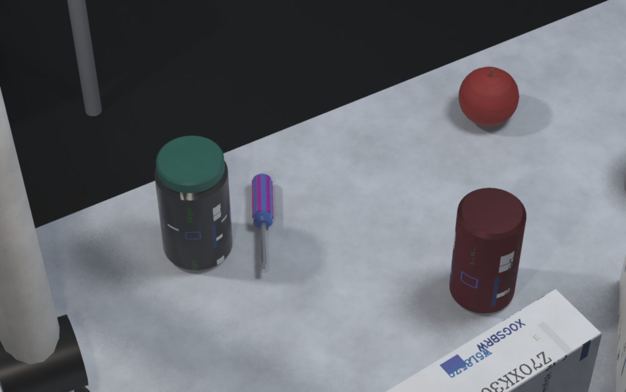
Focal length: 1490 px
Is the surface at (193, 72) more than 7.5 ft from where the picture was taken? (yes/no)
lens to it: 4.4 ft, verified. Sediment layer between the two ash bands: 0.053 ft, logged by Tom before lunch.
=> No
